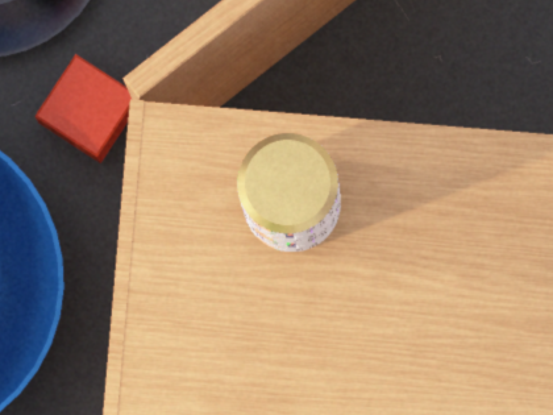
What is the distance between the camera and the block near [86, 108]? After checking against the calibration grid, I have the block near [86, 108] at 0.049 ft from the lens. I think there's been a mix-up: it looks like 11.9 ft, not 0.049 ft.
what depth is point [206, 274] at 11 ft
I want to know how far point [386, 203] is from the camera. 11 ft
